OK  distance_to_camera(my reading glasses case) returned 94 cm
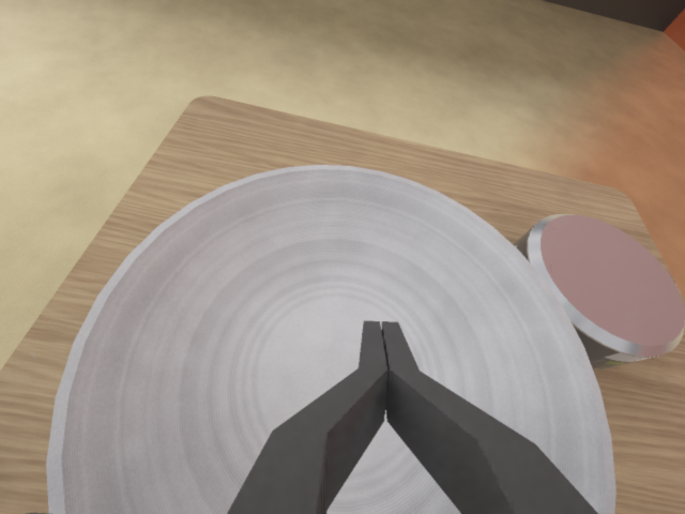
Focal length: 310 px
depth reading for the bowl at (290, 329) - 14.8 cm.
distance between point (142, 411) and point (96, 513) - 2.8 cm.
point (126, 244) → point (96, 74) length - 16.3 cm.
